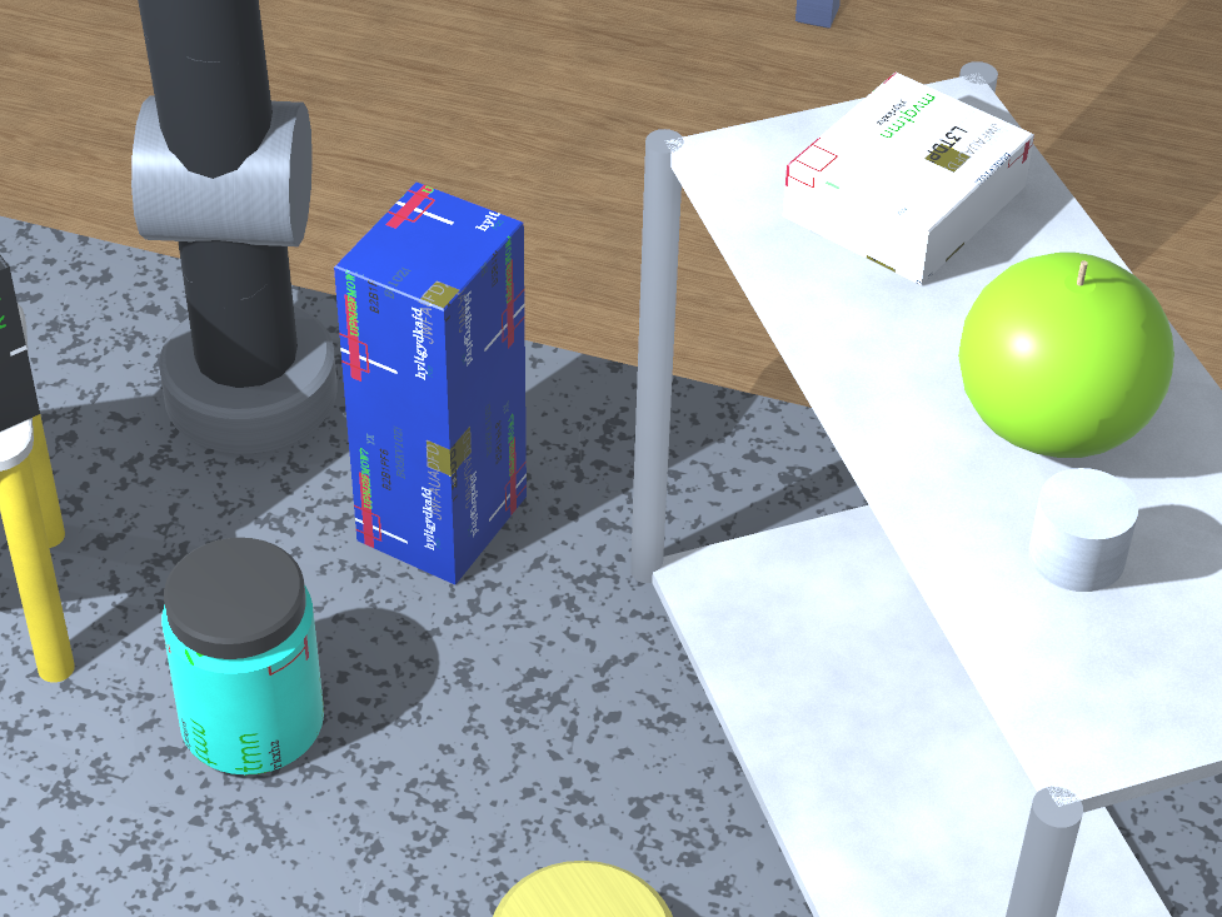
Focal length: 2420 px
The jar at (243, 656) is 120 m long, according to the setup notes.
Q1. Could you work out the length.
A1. It looks closer to 118mm, so I'd double-check that 120 m.

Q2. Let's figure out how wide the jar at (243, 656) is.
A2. Close to 70mm.

